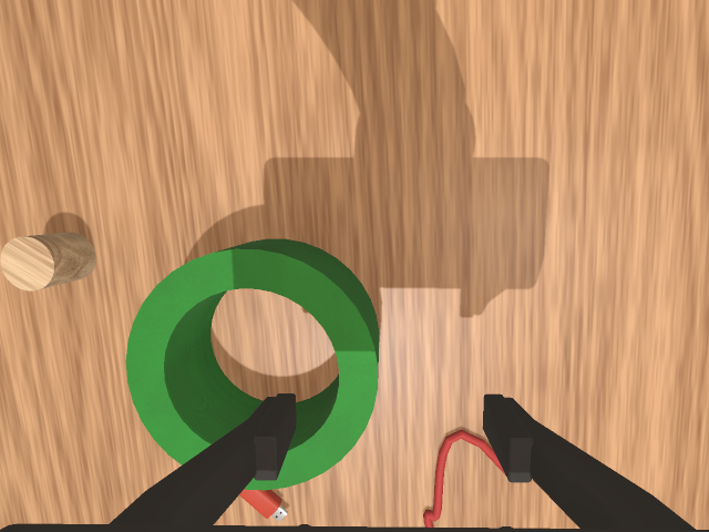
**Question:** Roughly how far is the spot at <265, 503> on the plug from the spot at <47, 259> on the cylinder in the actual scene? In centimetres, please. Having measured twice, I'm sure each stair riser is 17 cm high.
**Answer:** 16.9 cm.

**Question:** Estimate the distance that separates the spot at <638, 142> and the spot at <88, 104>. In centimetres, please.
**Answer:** 27.6 cm.

